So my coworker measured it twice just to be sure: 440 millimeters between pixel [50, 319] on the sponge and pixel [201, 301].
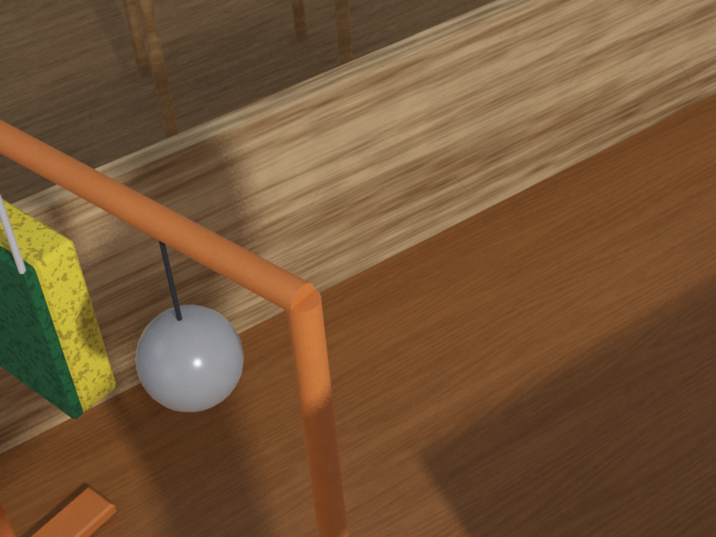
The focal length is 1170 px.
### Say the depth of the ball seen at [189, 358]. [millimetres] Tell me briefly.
Depth: 447 millimeters.

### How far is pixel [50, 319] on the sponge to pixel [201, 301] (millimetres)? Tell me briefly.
440 millimeters, as you mentioned.

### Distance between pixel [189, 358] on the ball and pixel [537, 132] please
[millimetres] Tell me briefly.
Straight line: 740 millimeters.

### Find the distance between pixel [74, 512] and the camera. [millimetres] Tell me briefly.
That's 893 millimeters.

